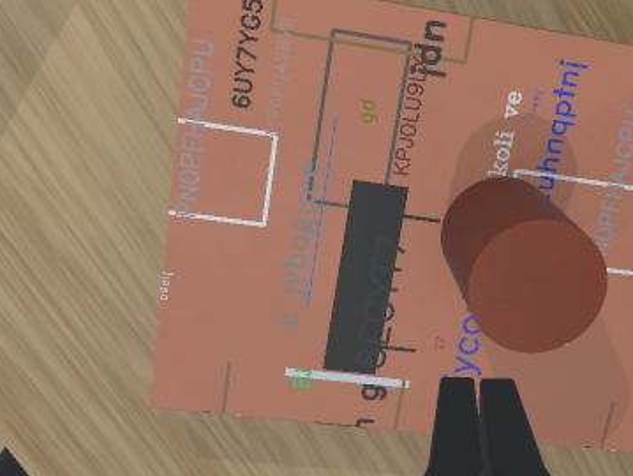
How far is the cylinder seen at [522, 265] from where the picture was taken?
roughly 8.9 inches
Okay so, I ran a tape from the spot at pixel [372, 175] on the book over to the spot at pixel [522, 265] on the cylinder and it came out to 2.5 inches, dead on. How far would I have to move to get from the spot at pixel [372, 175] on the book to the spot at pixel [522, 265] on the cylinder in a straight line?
2.5 inches
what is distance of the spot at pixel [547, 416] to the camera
roughly 11.6 inches
